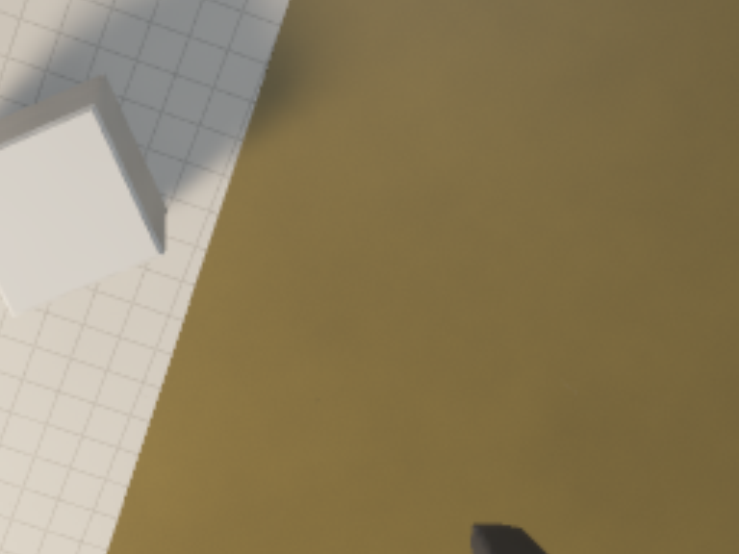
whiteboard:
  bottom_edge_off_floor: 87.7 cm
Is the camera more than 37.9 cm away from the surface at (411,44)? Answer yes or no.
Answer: no
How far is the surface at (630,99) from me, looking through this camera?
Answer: 32.6 cm
